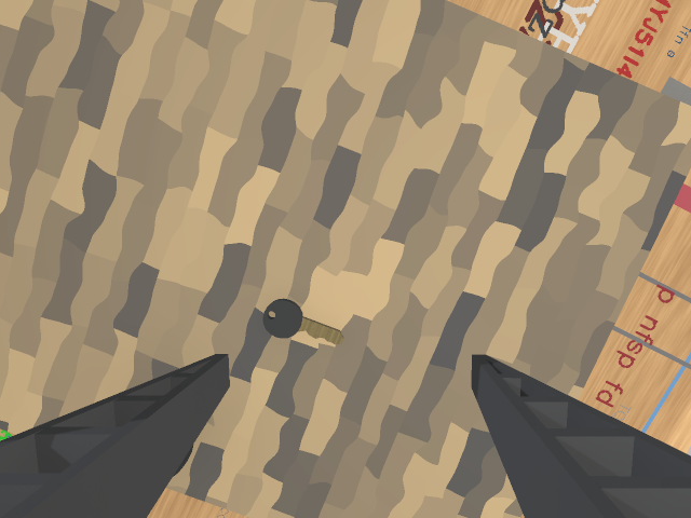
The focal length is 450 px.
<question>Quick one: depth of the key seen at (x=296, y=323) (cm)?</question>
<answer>About 21.8 centimetres.</answer>
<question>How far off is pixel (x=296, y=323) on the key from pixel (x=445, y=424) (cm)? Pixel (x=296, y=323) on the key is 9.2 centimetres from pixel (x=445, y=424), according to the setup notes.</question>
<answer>9.2 centimetres.</answer>
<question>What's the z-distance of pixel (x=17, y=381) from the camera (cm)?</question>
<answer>About 23.3 centimetres.</answer>
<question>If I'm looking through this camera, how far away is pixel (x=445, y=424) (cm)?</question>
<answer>About 22.5 centimetres.</answer>
